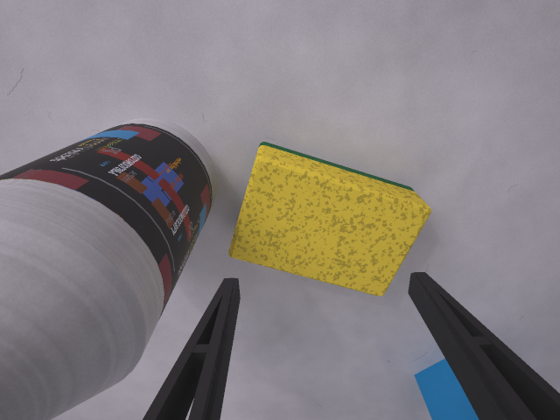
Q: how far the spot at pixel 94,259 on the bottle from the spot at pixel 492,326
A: 25.1cm
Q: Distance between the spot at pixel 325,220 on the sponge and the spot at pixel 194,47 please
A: 10.3cm
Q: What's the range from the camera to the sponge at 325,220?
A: 15.9cm
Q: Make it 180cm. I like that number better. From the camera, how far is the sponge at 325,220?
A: 15.9cm
